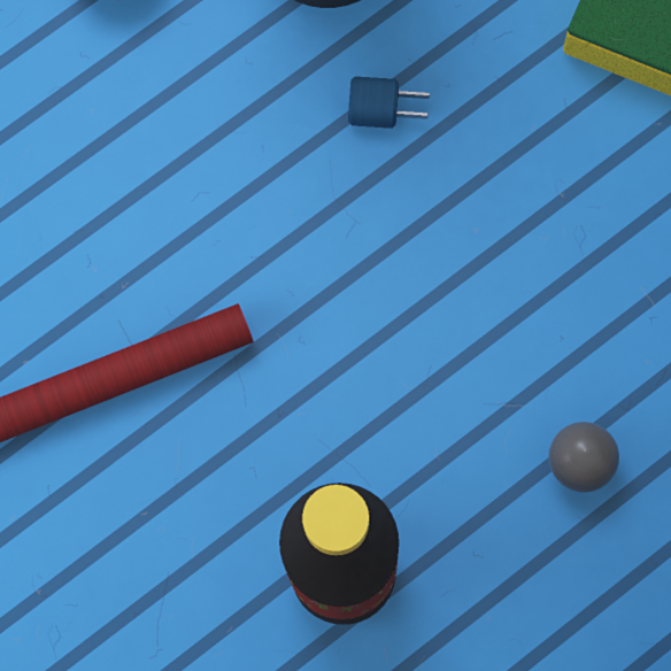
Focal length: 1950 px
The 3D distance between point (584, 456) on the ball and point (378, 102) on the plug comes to 24cm.
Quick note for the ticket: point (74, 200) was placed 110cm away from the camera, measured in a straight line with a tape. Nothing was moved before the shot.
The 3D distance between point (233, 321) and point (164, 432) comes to 7cm.
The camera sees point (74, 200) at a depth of 110cm.
